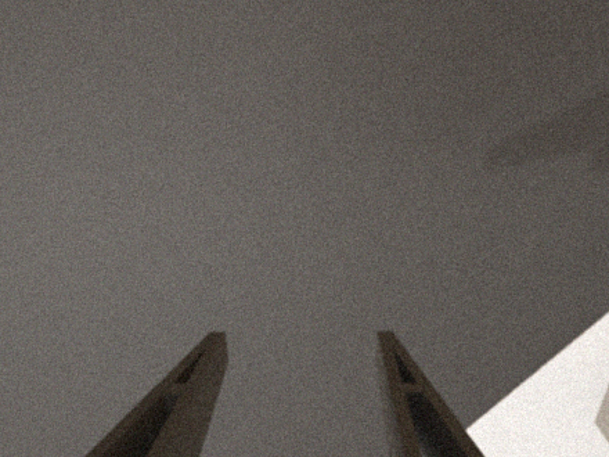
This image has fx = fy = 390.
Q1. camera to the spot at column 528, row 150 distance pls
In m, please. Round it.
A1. 0.12 m

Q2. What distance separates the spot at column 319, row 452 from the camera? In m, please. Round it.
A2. 0.19 m

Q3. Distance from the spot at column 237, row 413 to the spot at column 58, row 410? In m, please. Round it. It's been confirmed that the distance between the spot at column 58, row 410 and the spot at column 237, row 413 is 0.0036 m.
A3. 0.0036 m can't be right. It looks like about 0.08 m.

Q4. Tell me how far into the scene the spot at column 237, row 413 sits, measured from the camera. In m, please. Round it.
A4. 0.18 m

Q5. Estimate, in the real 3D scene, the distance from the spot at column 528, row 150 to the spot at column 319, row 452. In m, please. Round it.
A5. 0.16 m

